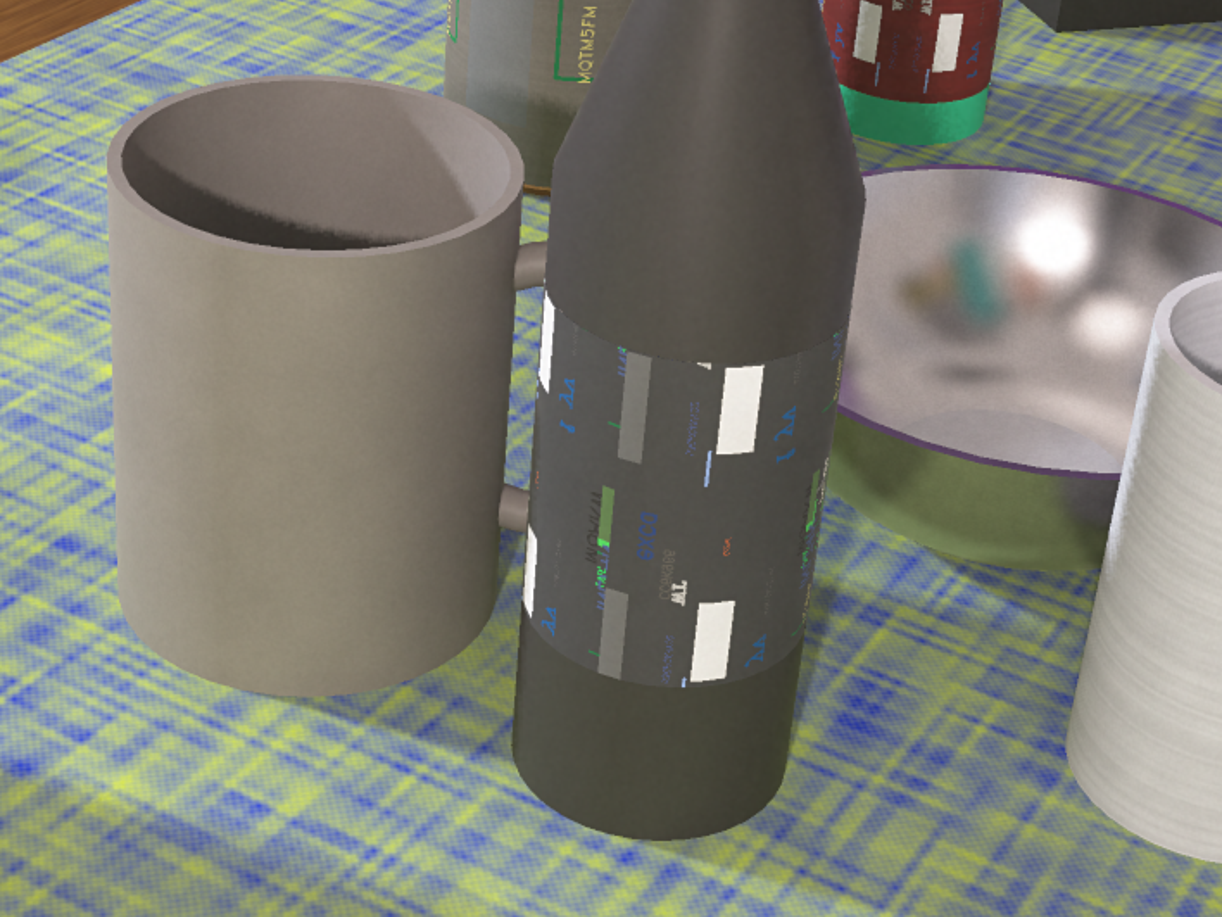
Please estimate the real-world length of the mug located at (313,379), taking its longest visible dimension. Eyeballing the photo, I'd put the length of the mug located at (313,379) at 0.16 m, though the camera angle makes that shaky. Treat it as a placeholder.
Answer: Around 0.139 m
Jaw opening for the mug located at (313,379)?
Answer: Around 0.085 m
